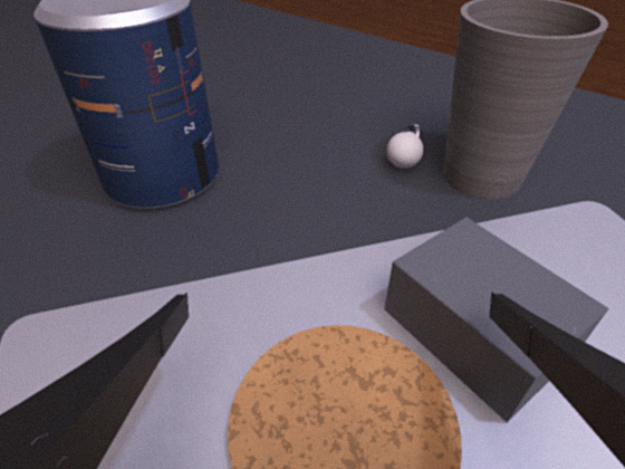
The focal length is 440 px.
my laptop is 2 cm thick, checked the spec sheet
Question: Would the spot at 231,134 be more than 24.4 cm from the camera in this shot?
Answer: Yes

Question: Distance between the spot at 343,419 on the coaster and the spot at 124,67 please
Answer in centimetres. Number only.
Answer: 18.2

